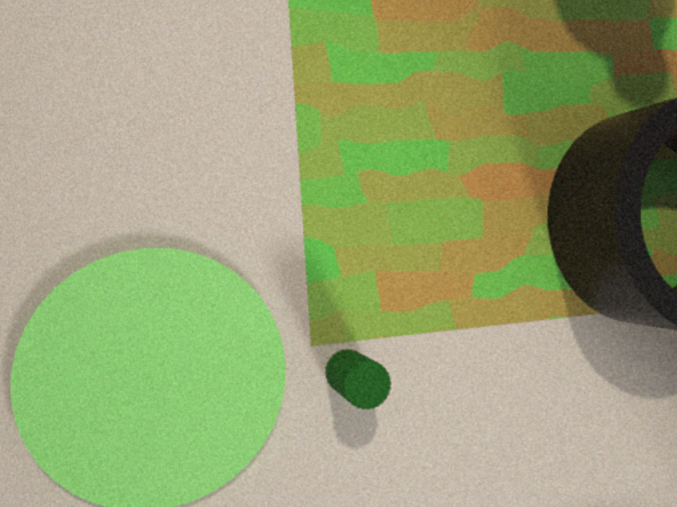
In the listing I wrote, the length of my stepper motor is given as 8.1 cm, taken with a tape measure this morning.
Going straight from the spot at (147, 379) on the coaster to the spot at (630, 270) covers 18.7 cm.
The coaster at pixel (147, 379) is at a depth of 25.6 cm.
